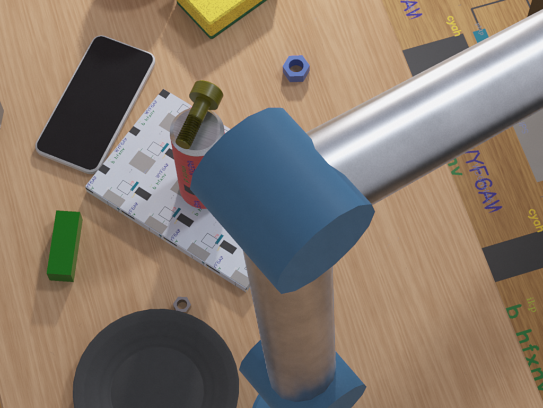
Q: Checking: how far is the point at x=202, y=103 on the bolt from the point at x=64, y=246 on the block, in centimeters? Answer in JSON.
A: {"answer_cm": 22.7}
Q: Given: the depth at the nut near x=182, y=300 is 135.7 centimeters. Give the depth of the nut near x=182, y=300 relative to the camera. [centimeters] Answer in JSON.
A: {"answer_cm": 135.7}
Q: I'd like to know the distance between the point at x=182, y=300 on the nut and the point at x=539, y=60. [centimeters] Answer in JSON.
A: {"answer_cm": 59.2}
